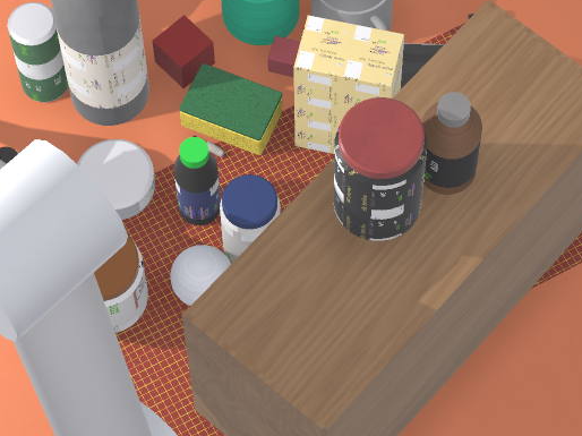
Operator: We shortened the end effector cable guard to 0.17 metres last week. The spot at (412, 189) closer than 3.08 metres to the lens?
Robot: Yep.
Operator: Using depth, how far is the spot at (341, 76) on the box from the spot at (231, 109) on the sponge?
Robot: 0.18 metres.
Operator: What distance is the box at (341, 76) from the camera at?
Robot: 2.26 metres.
